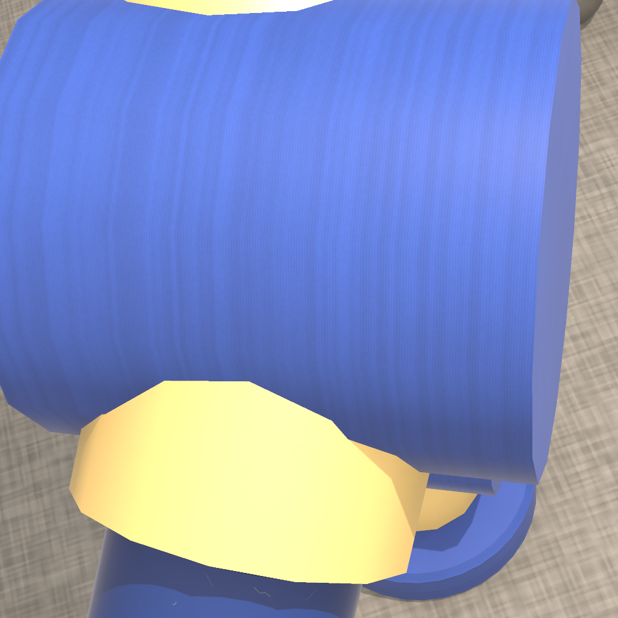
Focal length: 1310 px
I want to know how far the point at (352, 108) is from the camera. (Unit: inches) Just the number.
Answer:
9.7
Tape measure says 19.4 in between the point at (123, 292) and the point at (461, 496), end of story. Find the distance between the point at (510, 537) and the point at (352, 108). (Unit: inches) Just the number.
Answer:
20.7
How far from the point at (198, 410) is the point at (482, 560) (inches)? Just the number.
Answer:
19.4
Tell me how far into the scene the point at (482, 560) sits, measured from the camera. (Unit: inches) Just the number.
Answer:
28.7
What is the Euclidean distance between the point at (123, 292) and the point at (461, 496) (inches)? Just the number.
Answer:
19.4
